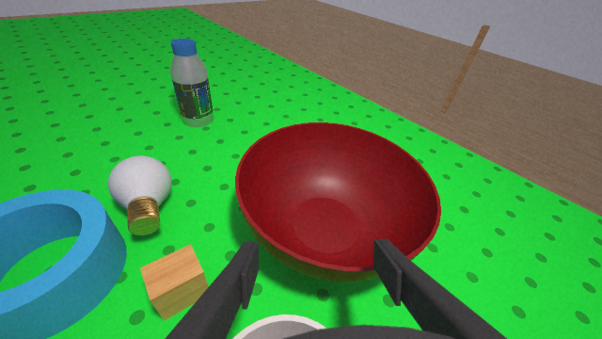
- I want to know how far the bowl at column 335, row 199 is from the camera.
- Maybe 31.4 cm.
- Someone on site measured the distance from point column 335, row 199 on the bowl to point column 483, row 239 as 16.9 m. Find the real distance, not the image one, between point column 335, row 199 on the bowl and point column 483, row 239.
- That 16.9 m doesn't fit this picture. I'd estimate 16.9 cm.
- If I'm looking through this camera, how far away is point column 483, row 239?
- Somewhere near 29.4 cm.
